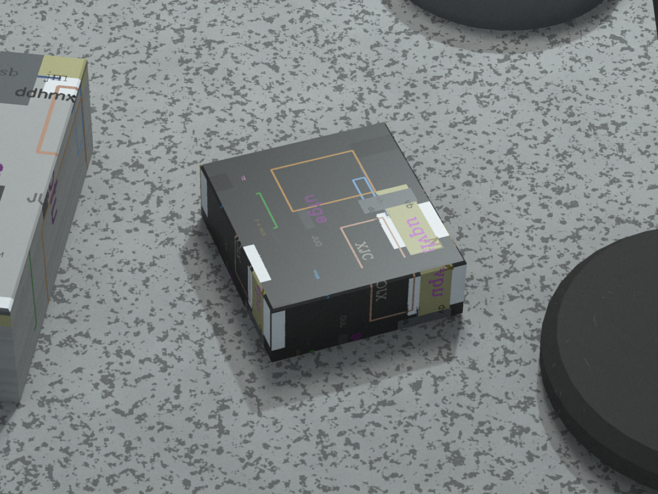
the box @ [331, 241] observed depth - 84.1 cm
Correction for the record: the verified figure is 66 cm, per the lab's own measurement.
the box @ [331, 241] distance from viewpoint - 66 cm
